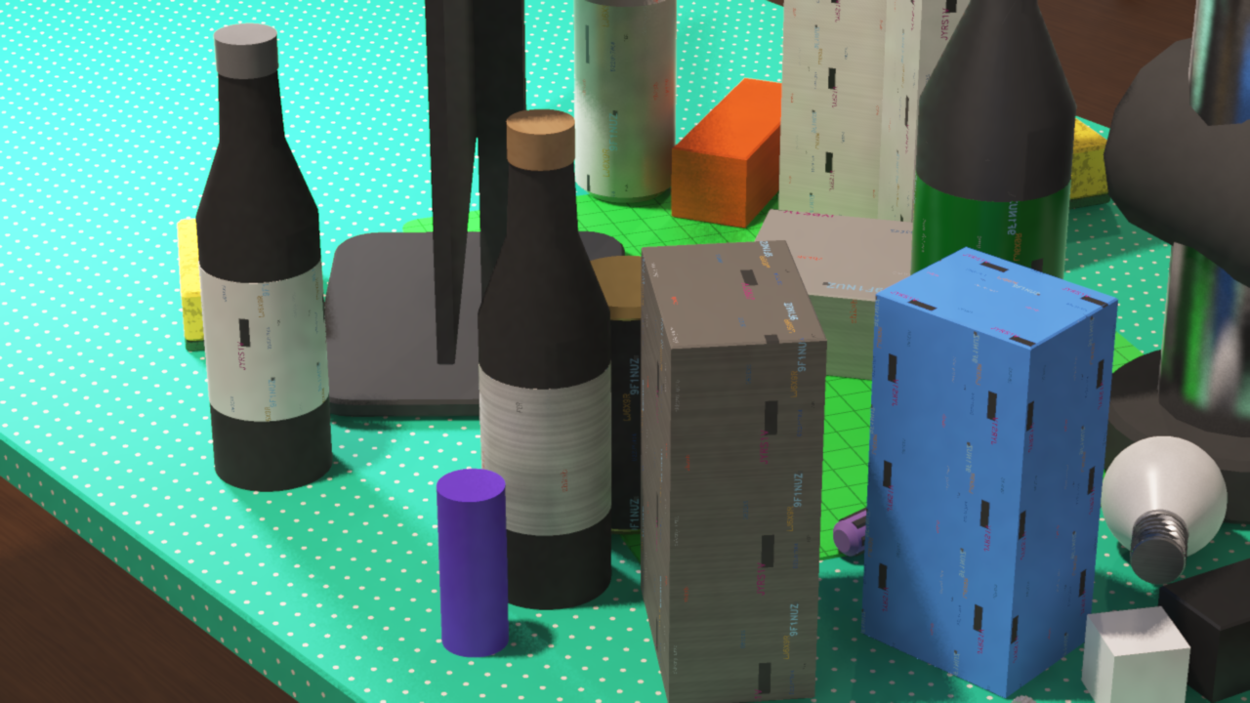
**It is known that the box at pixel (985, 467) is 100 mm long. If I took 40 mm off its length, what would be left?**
60 mm

